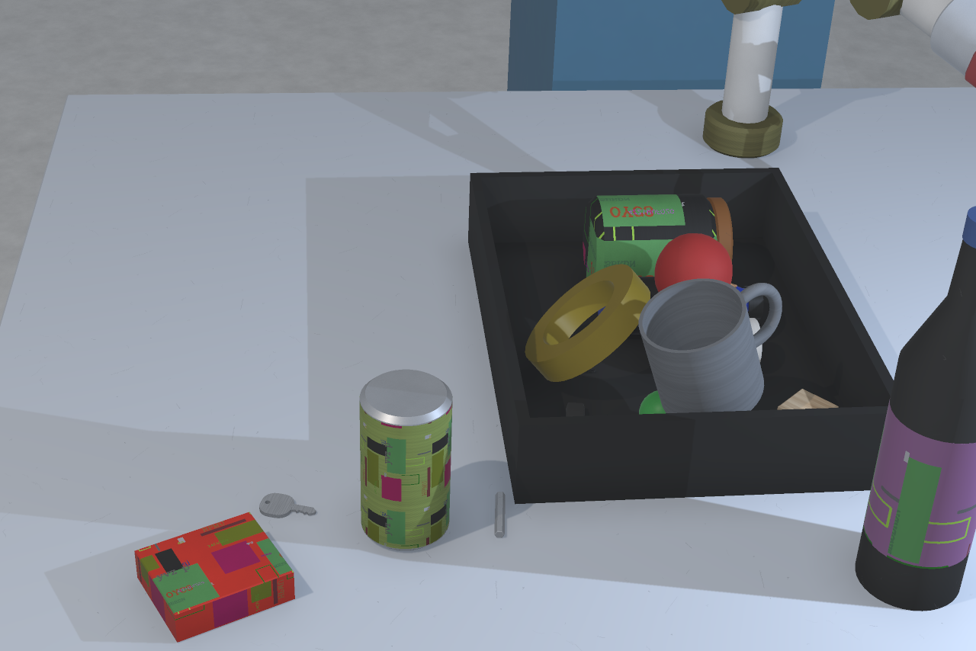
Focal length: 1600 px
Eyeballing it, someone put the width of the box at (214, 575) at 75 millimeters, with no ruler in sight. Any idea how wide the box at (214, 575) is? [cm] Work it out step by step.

Distance from the camera: about 112.0 cm
Edges: (150, 598), (278, 551)
Span in pixels = sqrt((278 - 150)^2 + (598 - 551)^2) = 136 px
Real span = distance from the camera * span in pixels / focal length = 112.0 * 136 / 1600 = 9.5 cm
